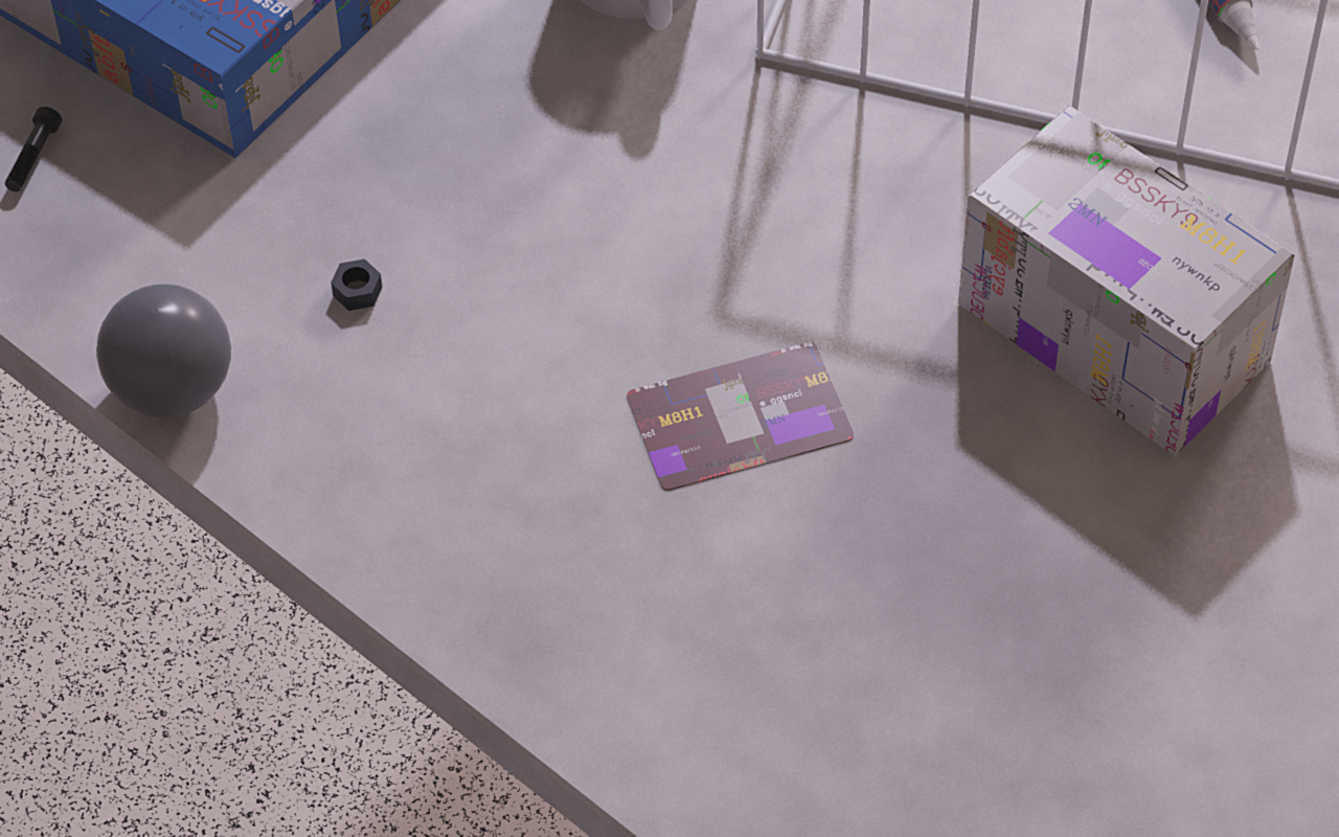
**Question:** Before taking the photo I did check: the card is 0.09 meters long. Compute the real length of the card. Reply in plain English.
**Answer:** The overall length of the card works out to 0.09 meters.

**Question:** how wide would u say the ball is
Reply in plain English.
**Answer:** The physical width of the ball comes out to 0.06 meters.

